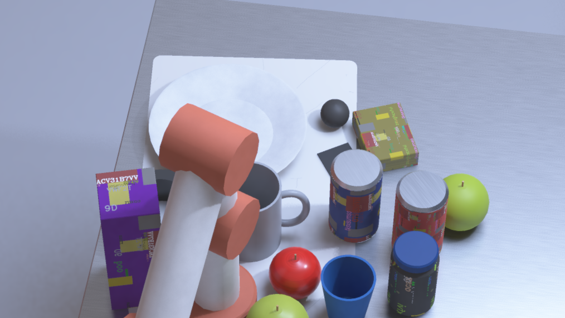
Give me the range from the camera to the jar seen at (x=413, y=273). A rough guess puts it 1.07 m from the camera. 2.25 m.
